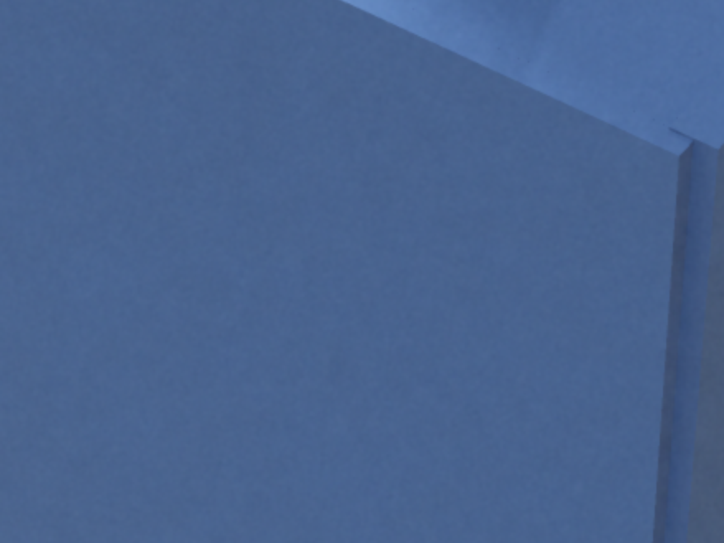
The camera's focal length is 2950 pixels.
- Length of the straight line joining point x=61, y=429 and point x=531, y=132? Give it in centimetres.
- 15.5 cm
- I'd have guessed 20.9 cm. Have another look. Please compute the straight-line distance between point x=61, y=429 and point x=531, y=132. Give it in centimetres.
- 15.5 cm
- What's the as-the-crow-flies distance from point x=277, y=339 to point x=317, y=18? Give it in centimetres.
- 7.1 cm
